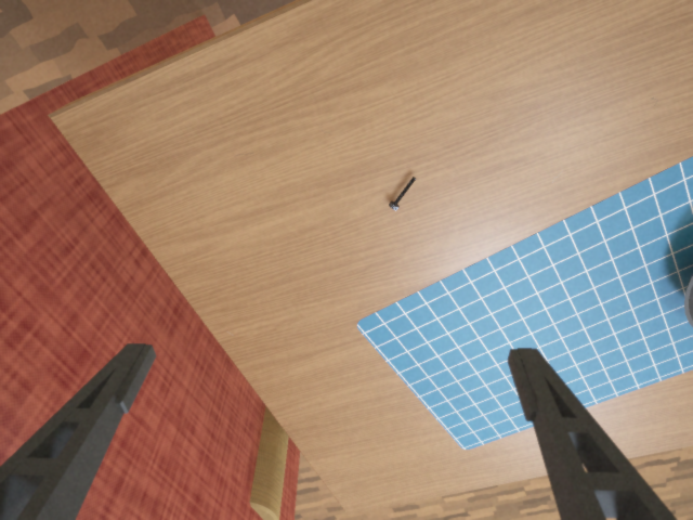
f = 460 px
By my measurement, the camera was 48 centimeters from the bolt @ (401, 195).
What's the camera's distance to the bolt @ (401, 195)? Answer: 48 centimeters
